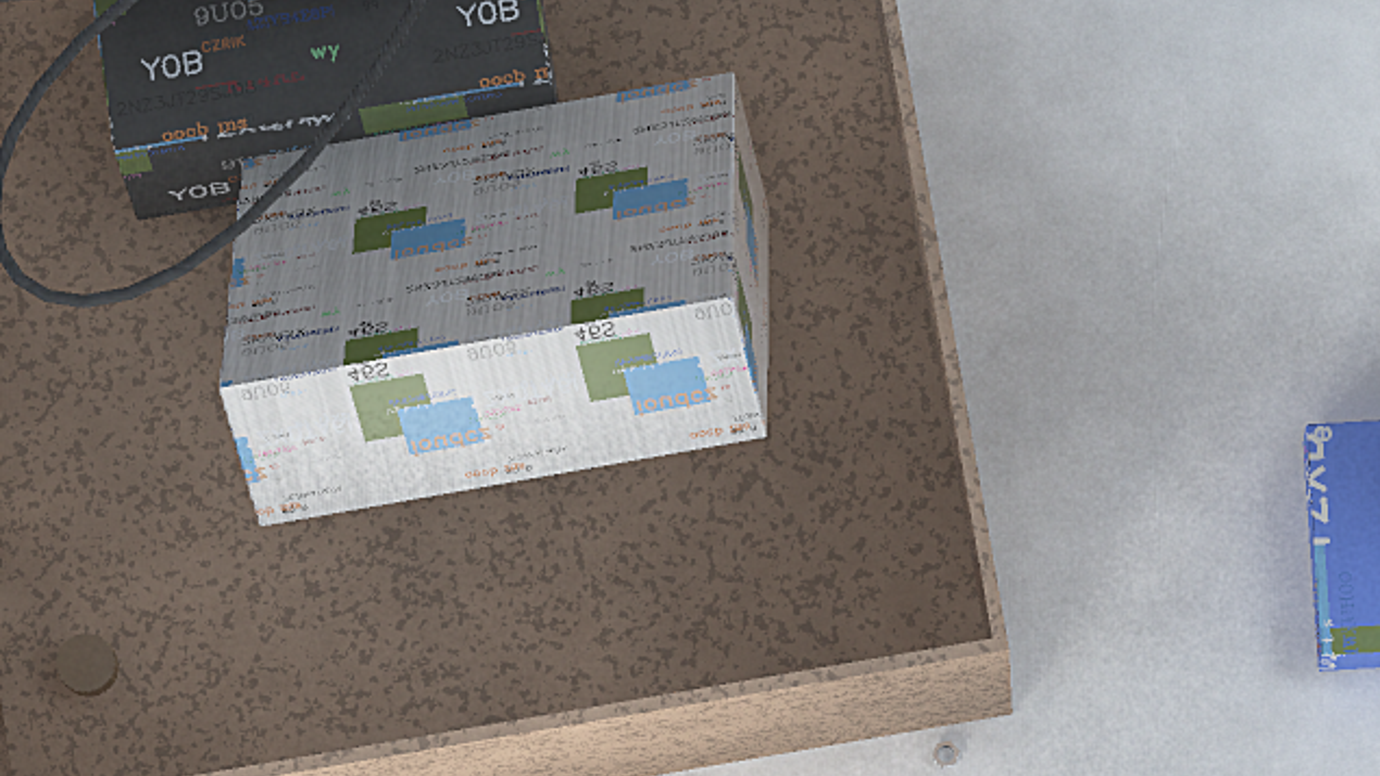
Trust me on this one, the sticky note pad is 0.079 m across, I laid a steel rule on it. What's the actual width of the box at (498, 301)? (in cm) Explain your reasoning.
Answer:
Depth ≈ 321.5 cm
Opposite edges: (225, 346), (765, 251)
Apparent span = √((765 − 225)² + (346 − 251)²) = 548 px
Focal length ≈ 8390 px
True span = depth × apparent span / focal length = 321.5 × 548 / 8390 = 21.0 cm
